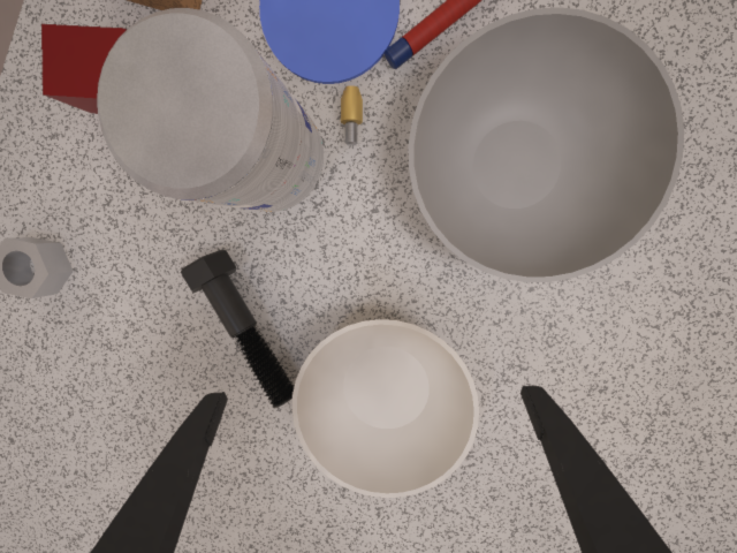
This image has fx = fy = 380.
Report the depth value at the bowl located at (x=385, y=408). 269 millimeters.
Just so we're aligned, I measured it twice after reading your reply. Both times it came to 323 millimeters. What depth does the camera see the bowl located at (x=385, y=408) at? 323 millimeters.
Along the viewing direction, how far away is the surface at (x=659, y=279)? 297 millimeters.
